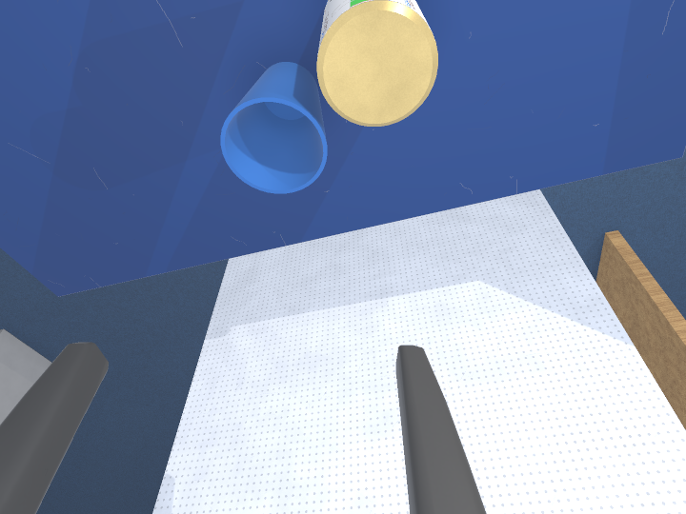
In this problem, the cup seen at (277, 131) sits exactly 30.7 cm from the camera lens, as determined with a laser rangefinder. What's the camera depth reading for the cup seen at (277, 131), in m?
0.307 m.

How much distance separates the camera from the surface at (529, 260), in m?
Approx. 0.675 m.

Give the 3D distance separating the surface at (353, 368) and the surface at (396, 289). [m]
Approx. 0.163 m.

